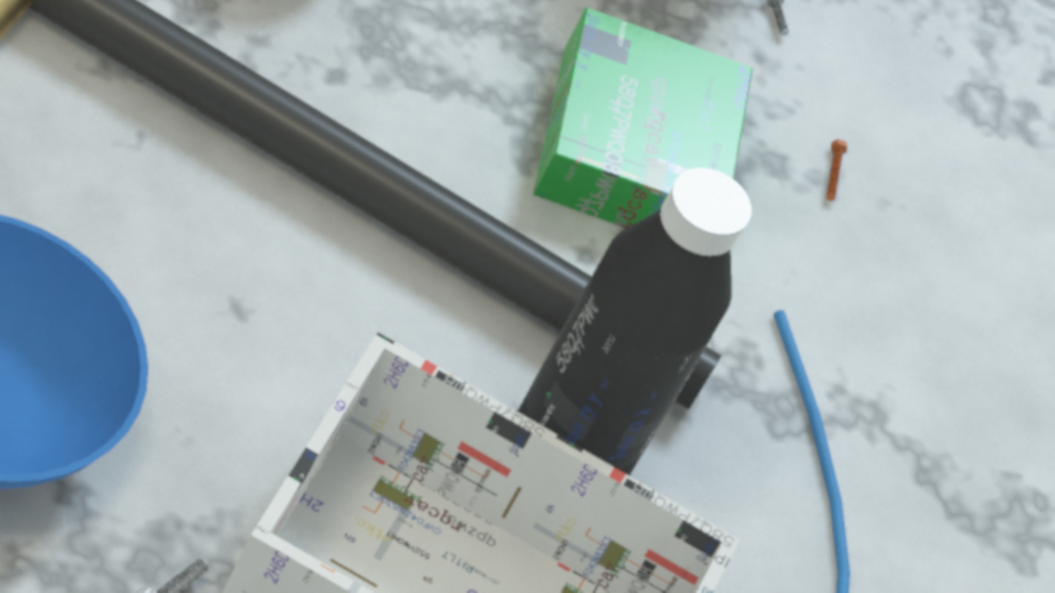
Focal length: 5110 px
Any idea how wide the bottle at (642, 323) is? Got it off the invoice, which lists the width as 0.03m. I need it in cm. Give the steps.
Physical size = 3.0 cm (as stated)
No estimate is needed, so the answer is 3.0 cm.
